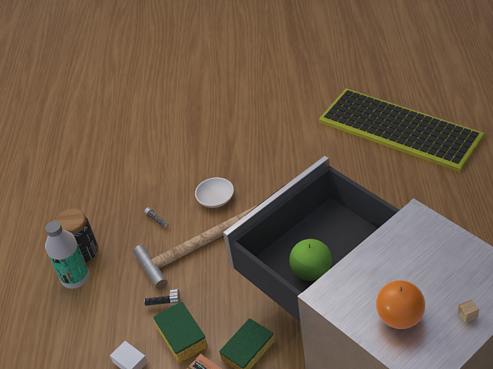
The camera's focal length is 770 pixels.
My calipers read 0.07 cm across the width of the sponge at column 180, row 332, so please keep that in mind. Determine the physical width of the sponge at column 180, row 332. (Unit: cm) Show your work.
0.07 cm can't be right, so I'll go by the picture.
Distance ~ 142.9 cm
Endpoints: (165, 341), (196, 322)
Span in pixels = sqrt((196 - 165)**2 + (341 - 322)**2) = 36 px
Real span = distance * span in pixels / focal length = 142.9 * 36 / 770 = 6.7 cm
